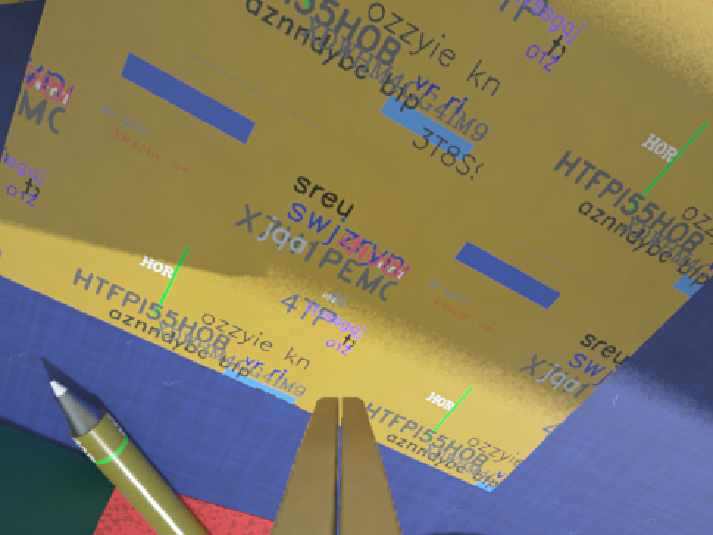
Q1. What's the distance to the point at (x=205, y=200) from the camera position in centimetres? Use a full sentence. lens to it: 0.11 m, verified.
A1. The z-distance from the camera to the point at (x=205, y=200) is 11 centimeters.

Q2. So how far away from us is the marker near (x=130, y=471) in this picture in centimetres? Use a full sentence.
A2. The distance between the lens and the marker near (x=130, y=471) is 16.9 centimeters.

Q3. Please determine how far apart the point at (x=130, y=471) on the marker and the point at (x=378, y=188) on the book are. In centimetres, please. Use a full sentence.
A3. In the real scene, the point at (x=130, y=471) on the marker and the point at (x=378, y=188) on the book are separated by 12.1 centimeters, point to point.

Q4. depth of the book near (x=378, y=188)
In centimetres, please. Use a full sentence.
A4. The camera depth at the book near (x=378, y=188) is 10.8 centimeters.

